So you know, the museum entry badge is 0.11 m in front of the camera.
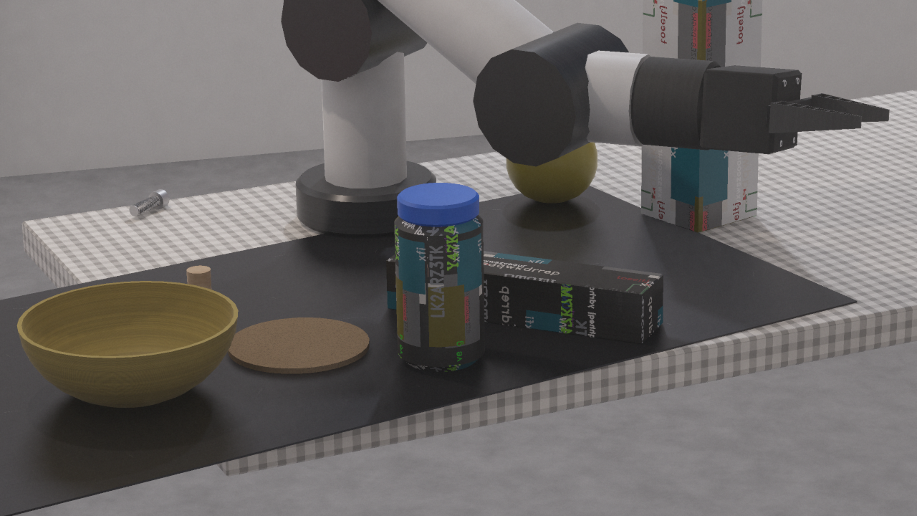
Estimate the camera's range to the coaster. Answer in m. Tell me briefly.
Looks like 1.7 m.
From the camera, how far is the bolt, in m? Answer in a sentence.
That's 2 m.
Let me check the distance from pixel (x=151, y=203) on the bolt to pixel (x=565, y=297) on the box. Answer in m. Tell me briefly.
Close to 0.5 m.
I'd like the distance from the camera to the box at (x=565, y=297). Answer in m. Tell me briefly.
About 1.7 m from the camera.
